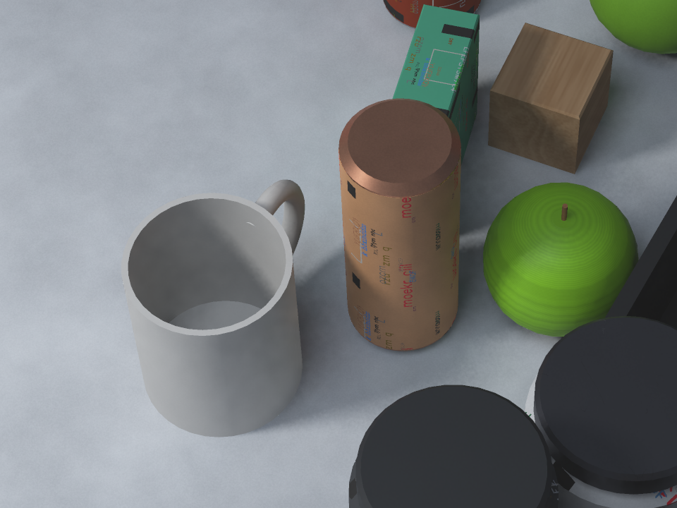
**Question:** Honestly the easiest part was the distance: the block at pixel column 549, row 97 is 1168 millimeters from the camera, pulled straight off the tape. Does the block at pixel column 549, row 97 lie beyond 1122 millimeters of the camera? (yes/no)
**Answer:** yes

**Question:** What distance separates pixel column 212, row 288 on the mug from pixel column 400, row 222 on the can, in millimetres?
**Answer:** 148

